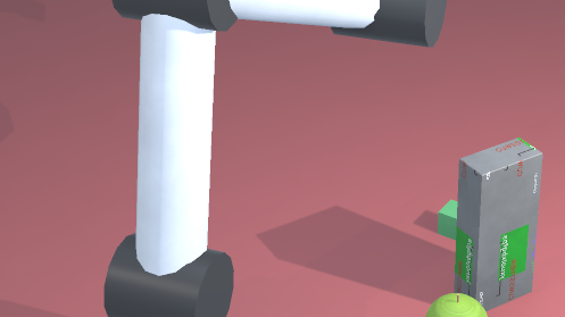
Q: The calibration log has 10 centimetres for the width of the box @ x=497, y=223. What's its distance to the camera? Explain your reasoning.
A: Physical span = 10.0 cm, as given
Opposite edges: (457, 220), (536, 227)
Span in pixels = sqrt((536 - 457)**2 + (227 - 220)**2) = 79 px
Focal length ~ 1110 px
Distance from the camera = focal length * physical span / span in pixels = 1110 * 10.0 / 79 = 140.5 cm
